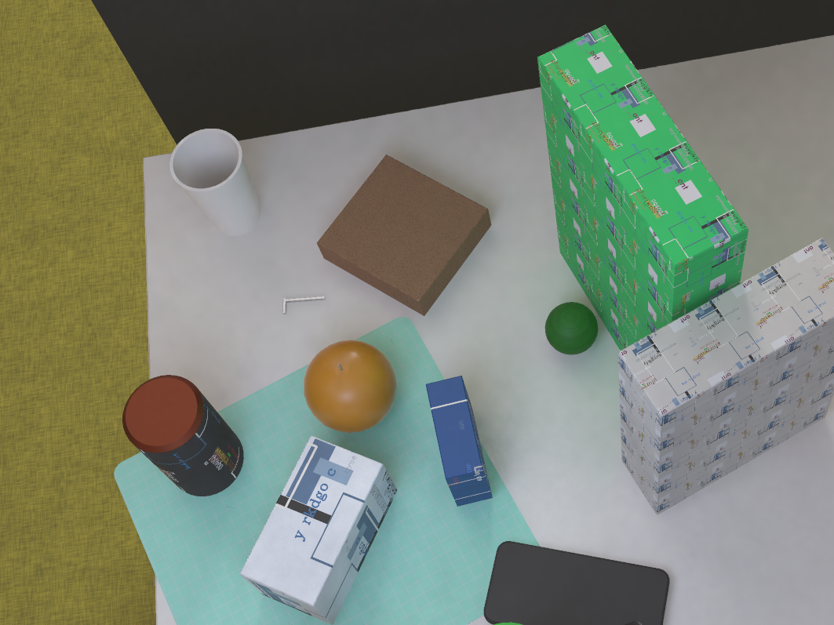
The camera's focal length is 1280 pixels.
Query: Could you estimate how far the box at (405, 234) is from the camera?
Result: 116.2 centimeters.
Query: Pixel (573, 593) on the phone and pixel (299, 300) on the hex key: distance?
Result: 37.1 centimeters.
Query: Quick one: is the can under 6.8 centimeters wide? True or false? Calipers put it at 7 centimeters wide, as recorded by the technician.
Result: False.
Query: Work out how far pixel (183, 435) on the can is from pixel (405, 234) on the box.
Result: 31.2 centimeters.
